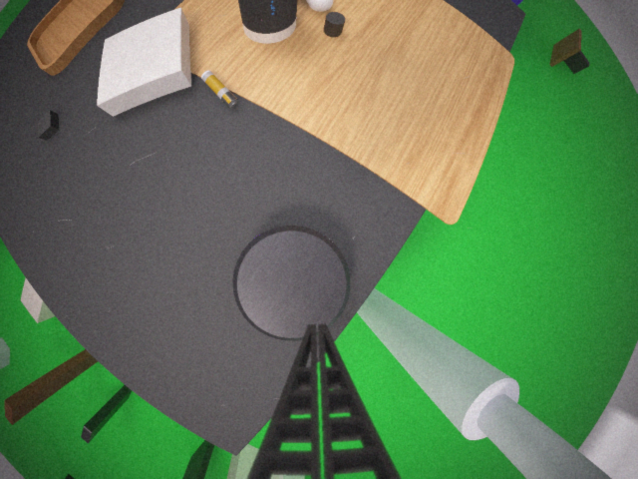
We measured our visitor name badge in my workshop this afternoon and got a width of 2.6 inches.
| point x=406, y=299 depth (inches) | 46.6 |
